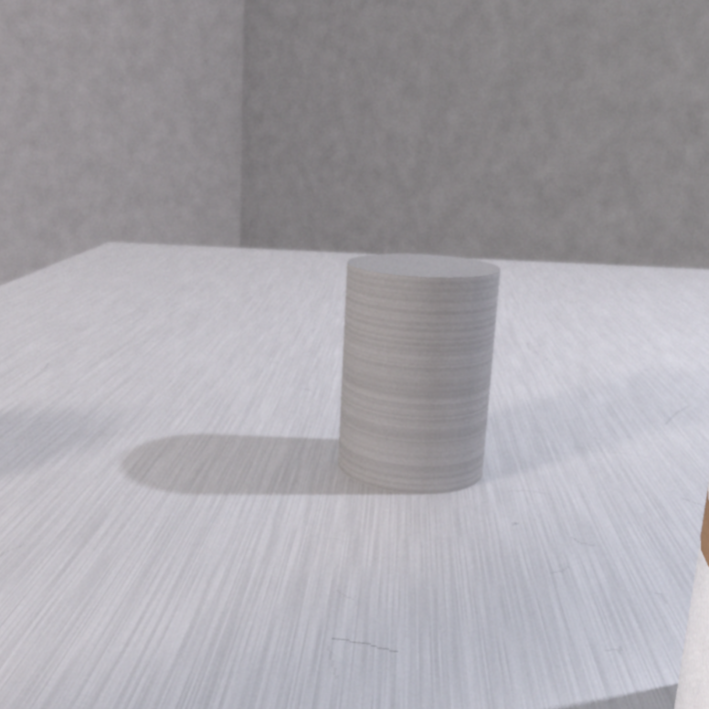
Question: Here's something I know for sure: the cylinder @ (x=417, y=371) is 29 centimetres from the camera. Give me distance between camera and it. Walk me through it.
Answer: Depth = 29.0 cm (as stated)
Answer: 29.0 cm
